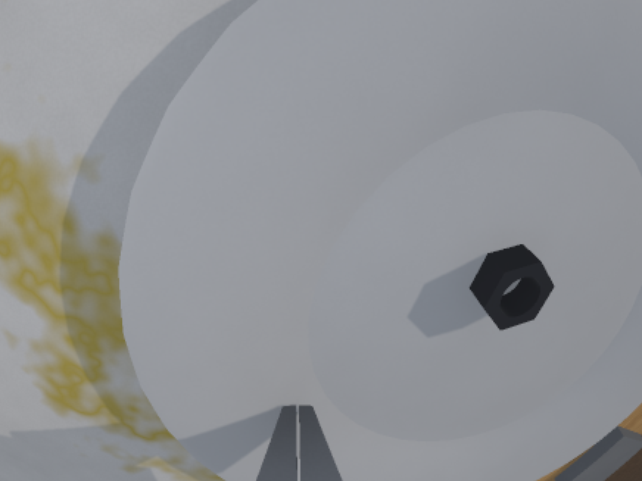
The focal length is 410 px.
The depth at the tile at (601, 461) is 17.7 centimeters.
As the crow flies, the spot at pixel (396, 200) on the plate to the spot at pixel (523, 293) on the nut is 4.8 centimeters.
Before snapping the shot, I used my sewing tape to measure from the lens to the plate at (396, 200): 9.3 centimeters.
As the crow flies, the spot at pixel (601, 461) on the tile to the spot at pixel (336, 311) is 21 centimeters.
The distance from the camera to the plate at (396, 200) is 9.3 centimeters.
